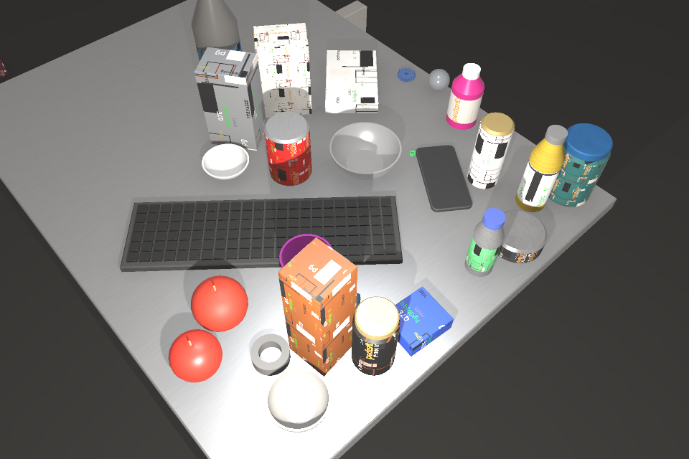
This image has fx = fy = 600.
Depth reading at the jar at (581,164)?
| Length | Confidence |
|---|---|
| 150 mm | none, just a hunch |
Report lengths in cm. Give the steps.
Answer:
True size ≈ 13.7 cm
Opposite edges: (571, 206), (593, 125)
Size in pixels = √((593 - 571)² + (206 - 125)²) = 84 px
Distance from the camera = focal length × true size / size in pixels = 600 × 13.7 / 84 = 97.9 cm
